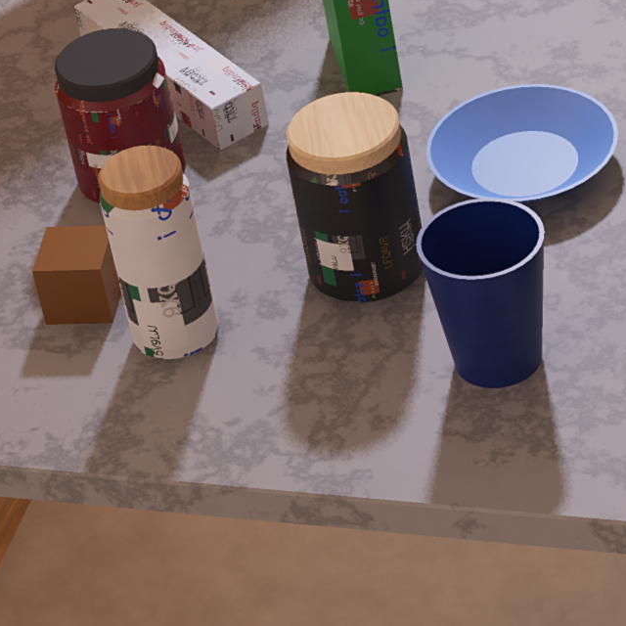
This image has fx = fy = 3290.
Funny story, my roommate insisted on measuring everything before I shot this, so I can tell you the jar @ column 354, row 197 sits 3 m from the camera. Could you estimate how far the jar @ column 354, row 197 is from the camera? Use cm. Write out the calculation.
Distance = 300.0 cm (your figure)
There's nothing to calculate: the depth is 300.0 cm.
